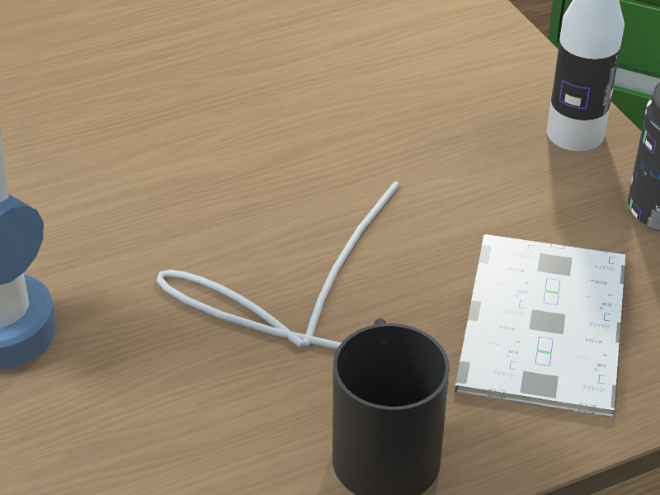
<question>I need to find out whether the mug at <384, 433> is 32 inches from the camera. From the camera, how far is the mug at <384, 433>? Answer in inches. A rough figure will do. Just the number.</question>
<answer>39</answer>
